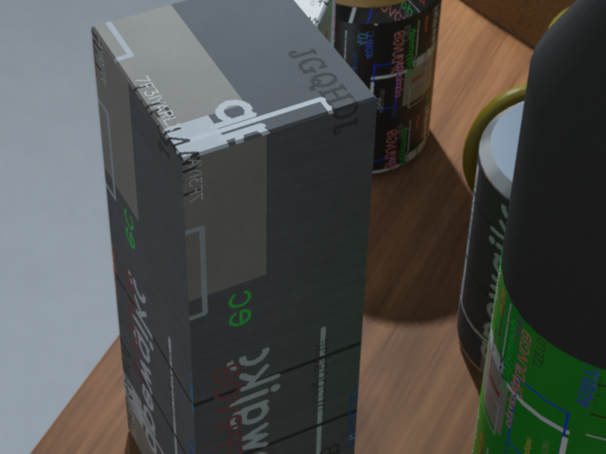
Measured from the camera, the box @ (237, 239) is 503 millimeters away.
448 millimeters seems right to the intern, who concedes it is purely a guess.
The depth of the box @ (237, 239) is 503 millimeters.
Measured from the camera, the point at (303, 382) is 569 millimeters away.
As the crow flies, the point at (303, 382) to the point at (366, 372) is 118 millimeters.
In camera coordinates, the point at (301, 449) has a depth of 596 millimeters.
